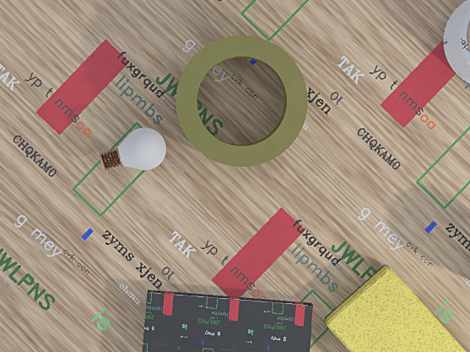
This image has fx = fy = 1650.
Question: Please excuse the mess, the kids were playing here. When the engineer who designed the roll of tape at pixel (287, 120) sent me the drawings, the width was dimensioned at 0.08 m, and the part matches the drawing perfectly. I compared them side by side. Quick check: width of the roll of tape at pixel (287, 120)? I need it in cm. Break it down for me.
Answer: Actual size = 8.0 cm (your figure)
So the width is 8.0 cm.
